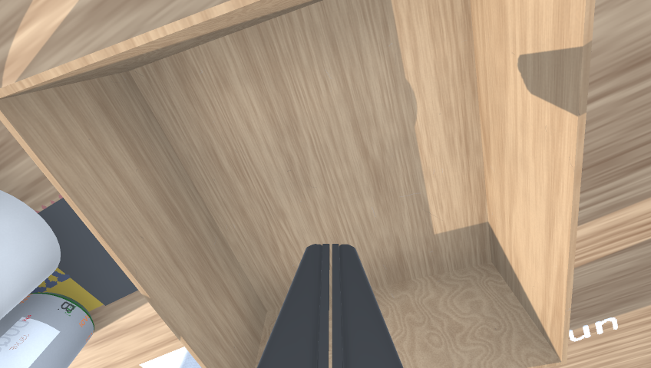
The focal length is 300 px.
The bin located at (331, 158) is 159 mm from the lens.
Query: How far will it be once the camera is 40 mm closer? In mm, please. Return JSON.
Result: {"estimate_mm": 119}
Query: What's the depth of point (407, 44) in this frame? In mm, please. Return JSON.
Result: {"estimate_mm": 134}
